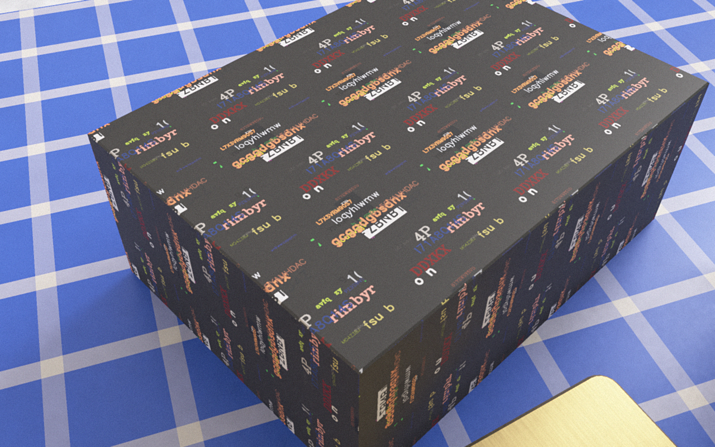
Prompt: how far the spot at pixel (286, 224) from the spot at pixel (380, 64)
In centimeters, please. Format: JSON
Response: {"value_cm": 11.2}

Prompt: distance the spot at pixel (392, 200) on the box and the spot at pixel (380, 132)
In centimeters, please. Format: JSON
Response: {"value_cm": 4.2}

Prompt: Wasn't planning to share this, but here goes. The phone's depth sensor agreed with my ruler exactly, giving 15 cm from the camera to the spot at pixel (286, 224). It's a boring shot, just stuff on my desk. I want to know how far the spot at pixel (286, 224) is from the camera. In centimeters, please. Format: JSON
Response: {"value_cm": 15}

